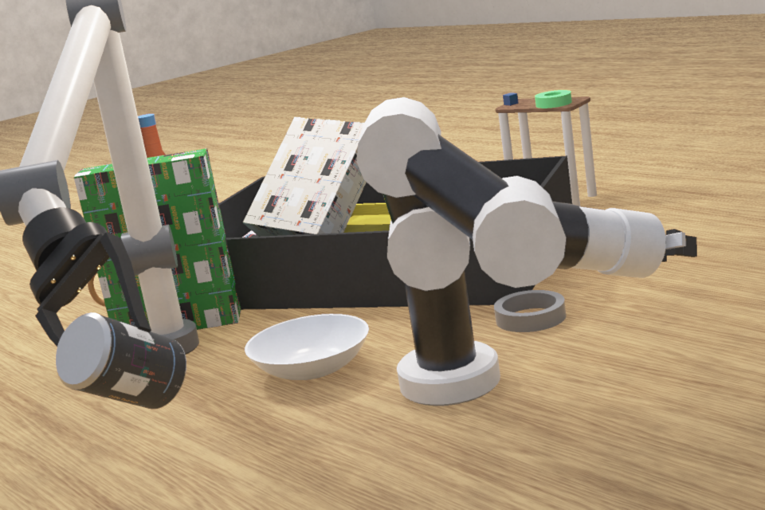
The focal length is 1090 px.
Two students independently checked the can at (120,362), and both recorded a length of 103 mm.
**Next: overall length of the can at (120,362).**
103 mm end to end.

